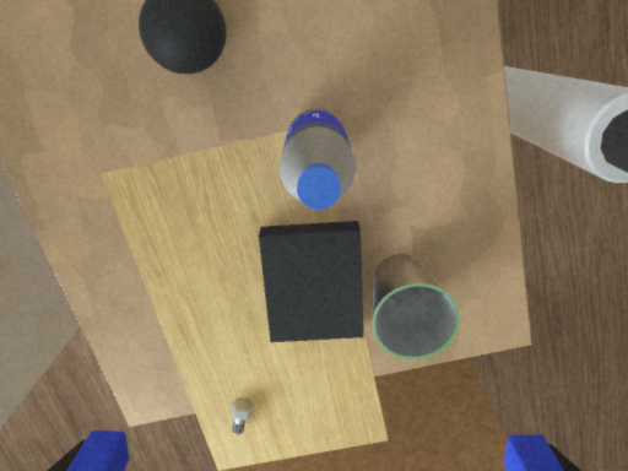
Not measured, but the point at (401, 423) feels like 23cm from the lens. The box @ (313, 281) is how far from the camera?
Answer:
53.6cm.
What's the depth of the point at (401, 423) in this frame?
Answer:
102.1cm.
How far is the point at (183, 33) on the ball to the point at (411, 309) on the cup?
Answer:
35.7cm.
